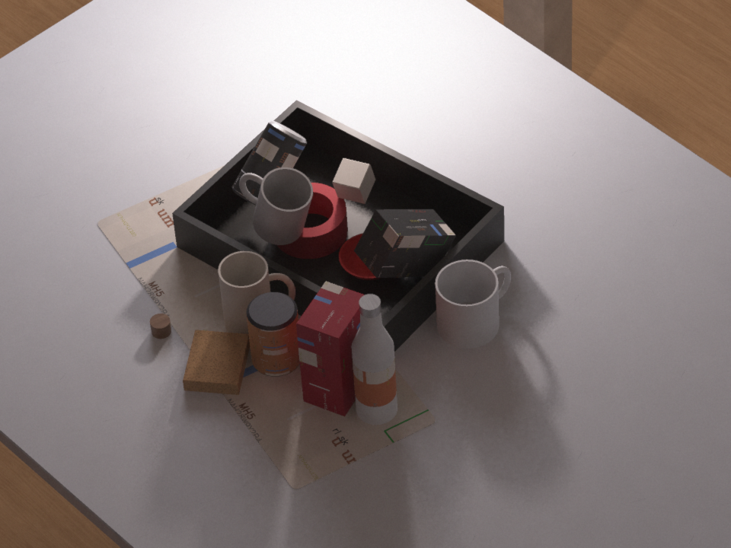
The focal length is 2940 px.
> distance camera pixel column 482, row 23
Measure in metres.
4.8 m
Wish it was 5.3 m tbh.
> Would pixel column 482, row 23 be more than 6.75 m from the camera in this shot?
Nope
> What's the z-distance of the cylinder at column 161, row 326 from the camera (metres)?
4.35 m
